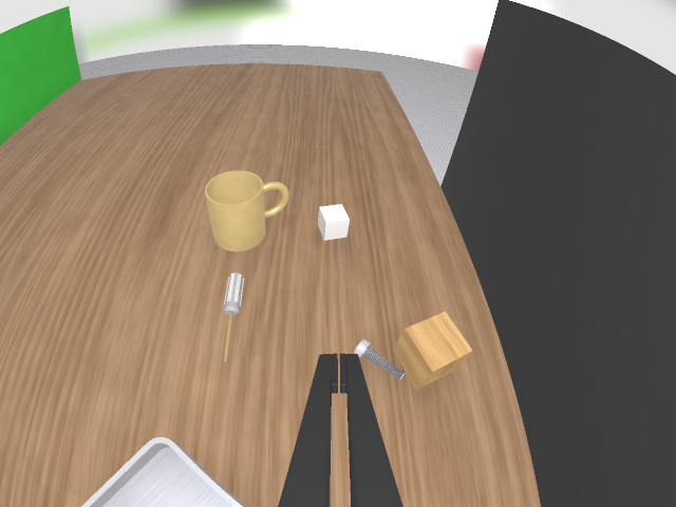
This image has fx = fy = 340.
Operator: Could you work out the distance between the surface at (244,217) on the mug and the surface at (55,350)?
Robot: 0.287 m
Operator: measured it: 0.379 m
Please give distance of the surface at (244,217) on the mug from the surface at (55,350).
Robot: 0.379 m
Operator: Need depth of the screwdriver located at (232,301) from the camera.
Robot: 0.462 m
